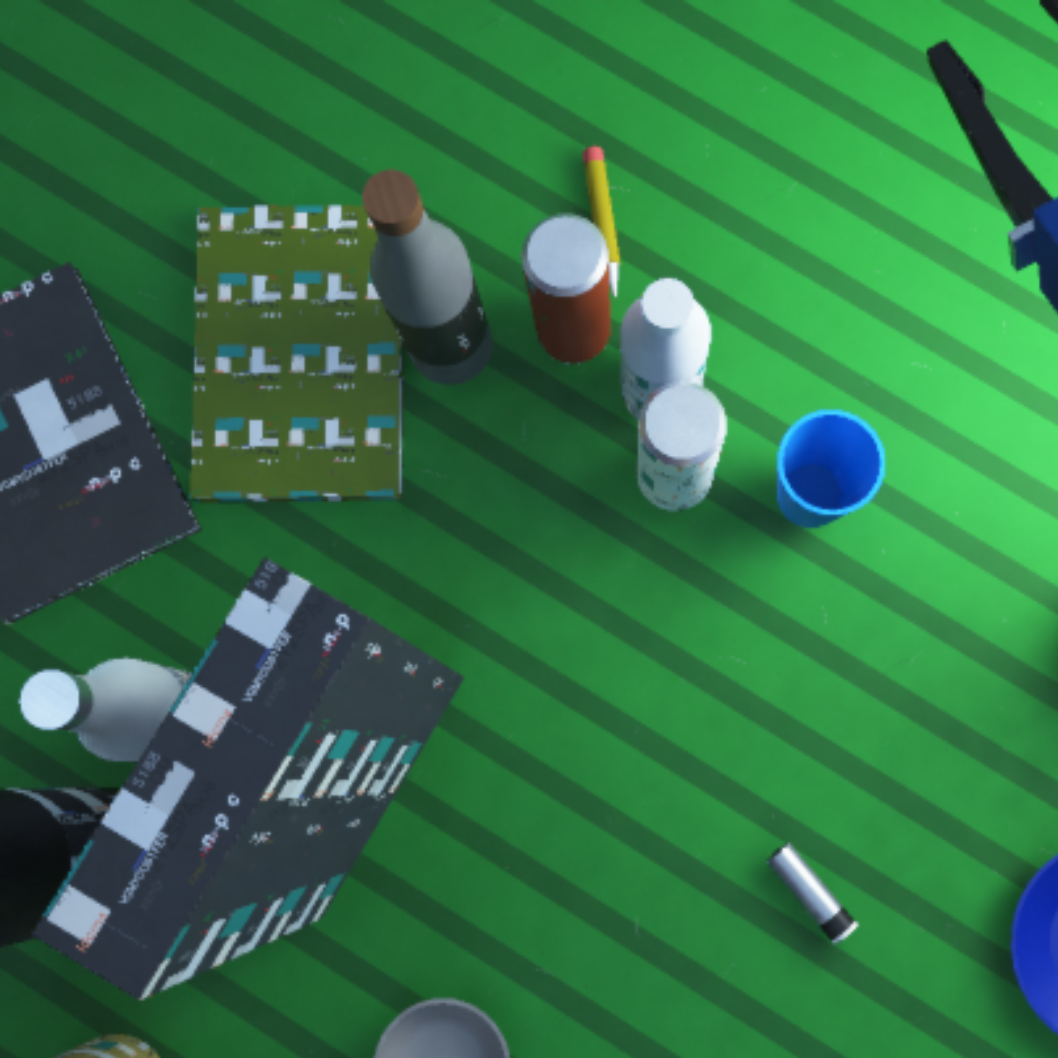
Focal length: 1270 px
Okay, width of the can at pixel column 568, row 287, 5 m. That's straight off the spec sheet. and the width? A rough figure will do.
That 5 m doesn't fit this picture. I'd estimate 5 centimeters.
